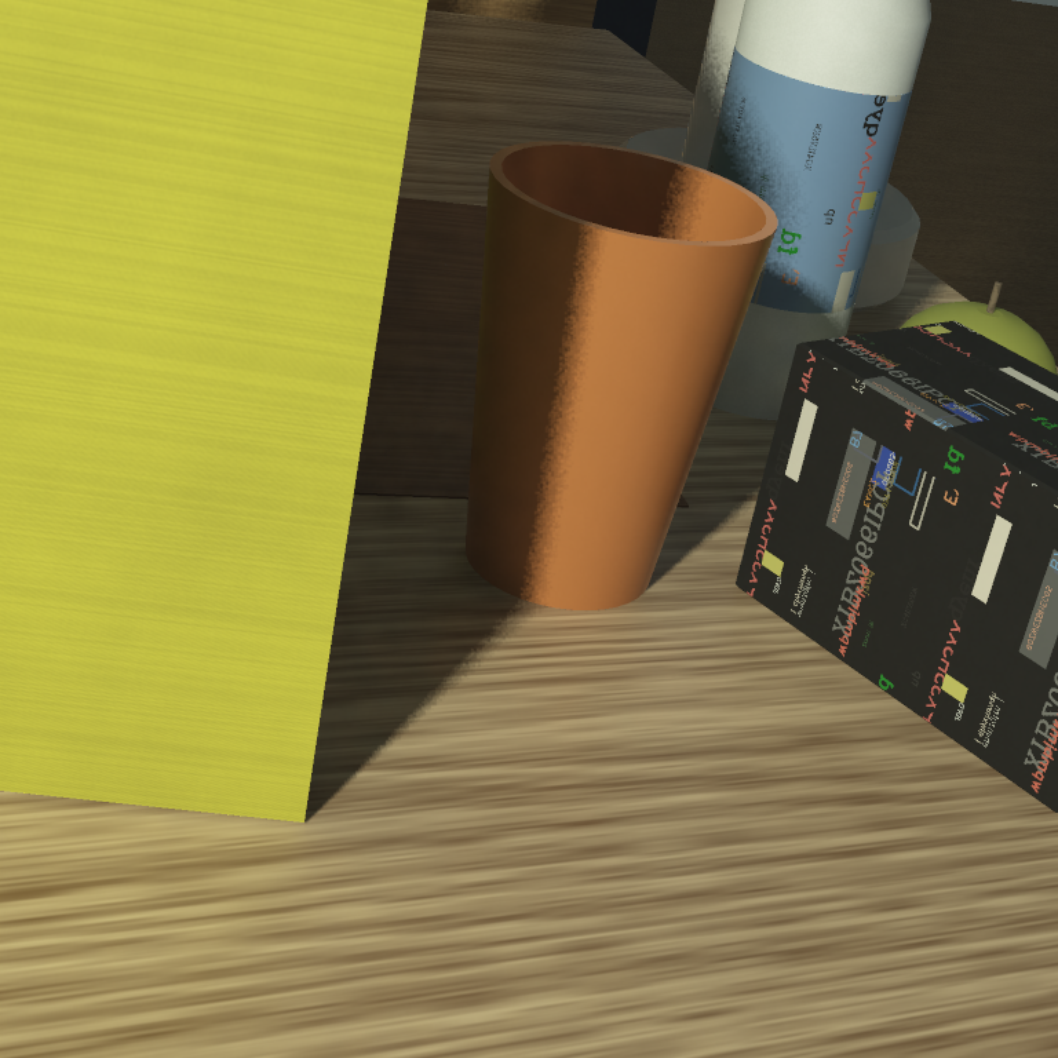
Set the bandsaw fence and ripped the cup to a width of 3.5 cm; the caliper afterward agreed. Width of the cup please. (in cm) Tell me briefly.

According to the information above, 3.5 cm.

